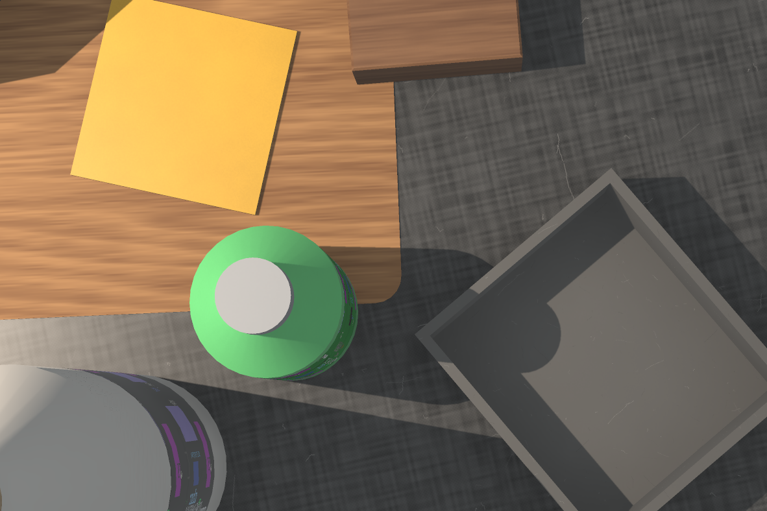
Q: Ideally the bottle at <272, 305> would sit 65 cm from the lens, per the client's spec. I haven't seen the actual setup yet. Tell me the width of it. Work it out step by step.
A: Distance from the camera: about 76.9 cm
Endpoints: (218, 361), (325, 253)
Size in pixels = sqrt((325 - 218)^2 + (361 - 253)^2) = 152 px
Focal length: about 1860 px
Actual size = distance from the camera * size in pixels / focal length = 76.9 * 152 / 1860 = 6.3 cm
